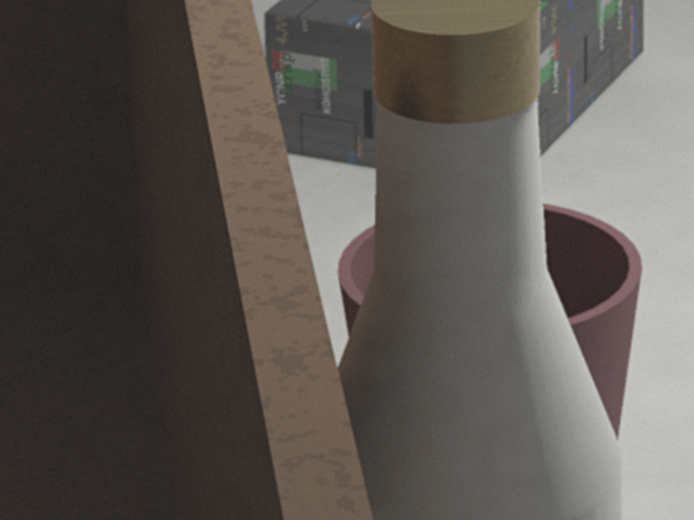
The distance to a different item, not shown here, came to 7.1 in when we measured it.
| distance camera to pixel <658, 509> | 36.8 in. |
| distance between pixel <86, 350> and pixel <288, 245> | 17.3 in. |
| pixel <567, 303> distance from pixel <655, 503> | 2.9 in. |
